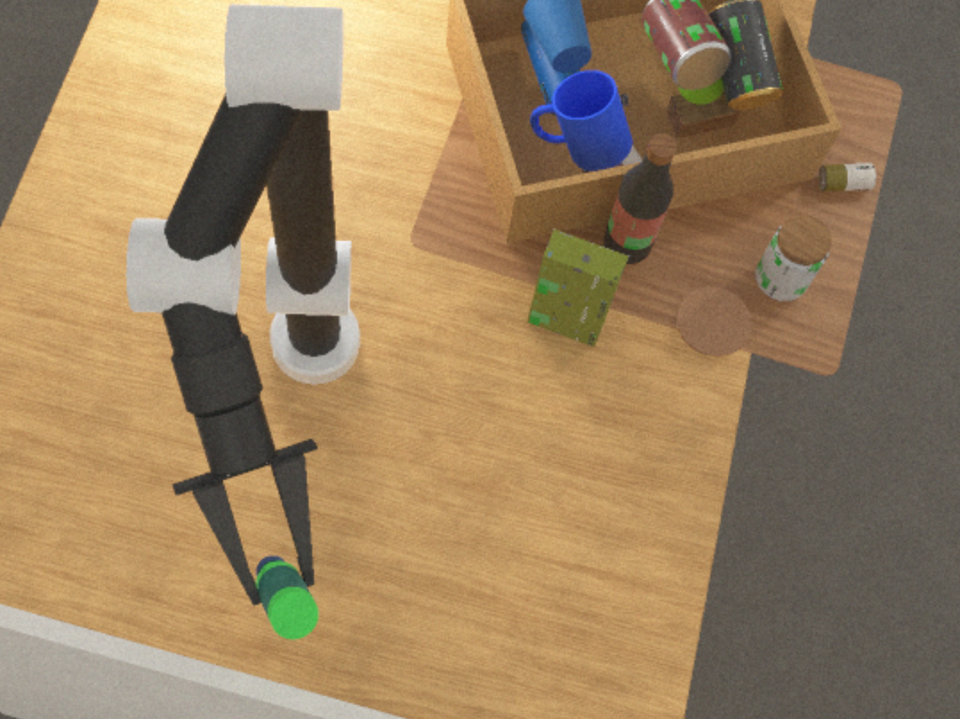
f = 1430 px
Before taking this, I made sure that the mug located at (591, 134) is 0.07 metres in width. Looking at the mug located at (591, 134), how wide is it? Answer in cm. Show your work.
Real span: about 7.0 cm (from the question)
Answer: 7.0 cm
